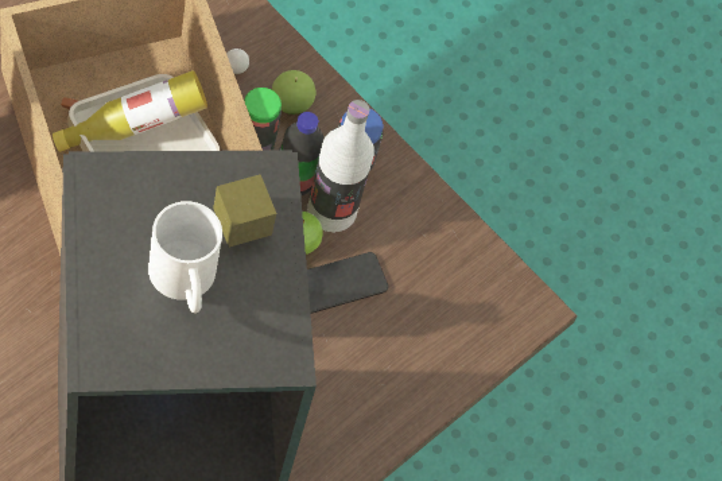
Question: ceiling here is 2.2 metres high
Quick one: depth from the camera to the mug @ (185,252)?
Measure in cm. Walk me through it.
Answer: Real size ~ 11.2 cm
Edges: (176, 298), (192, 202)
Size in the image = sqrt((192 - 176)**2 + (298 - 202)**2) = 97 px
Focal length ~ 2070 px
Distance = focal length * real size / size in the image = 2070 * 11.2 / 97 = 239.0 cm
